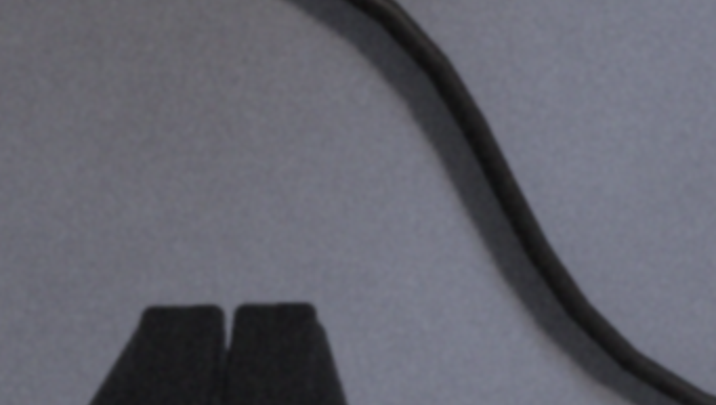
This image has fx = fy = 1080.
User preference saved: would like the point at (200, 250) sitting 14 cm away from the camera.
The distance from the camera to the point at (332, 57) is 14.4 cm.
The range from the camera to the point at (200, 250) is 15.5 cm.
